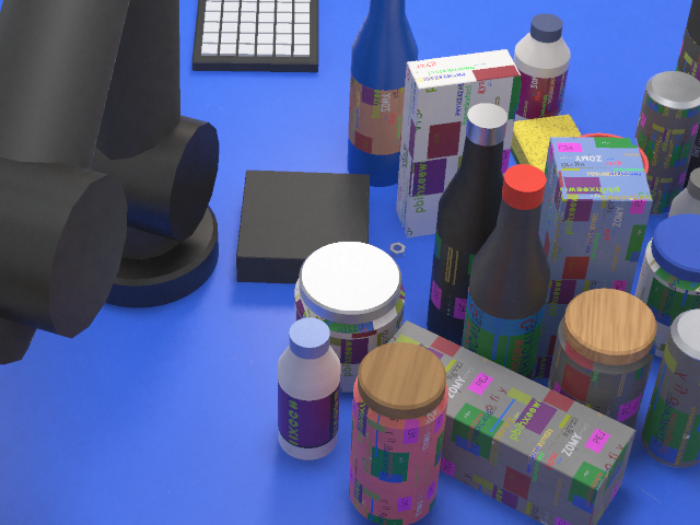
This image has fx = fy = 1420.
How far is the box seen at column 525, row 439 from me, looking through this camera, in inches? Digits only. 41.4
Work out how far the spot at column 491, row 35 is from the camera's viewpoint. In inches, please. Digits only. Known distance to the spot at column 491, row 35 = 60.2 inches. 60.2
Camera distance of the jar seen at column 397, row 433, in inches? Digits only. 39
